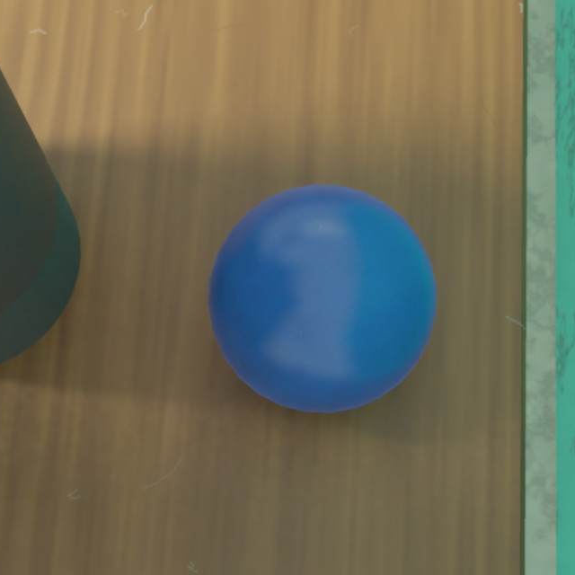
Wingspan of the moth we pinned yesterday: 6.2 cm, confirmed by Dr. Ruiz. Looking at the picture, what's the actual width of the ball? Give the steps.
Distance from the camera ≈ 36.3 cm
Endpoints: (221, 248), (423, 349)
Apparent size = √((423 - 221)² + (349 - 248)²) = 226 px
Focal length ≈ 1280 px
True size = distance from the camera · apparent size / focal length = 36.3 · 226 / 1280 = 6.4 cm
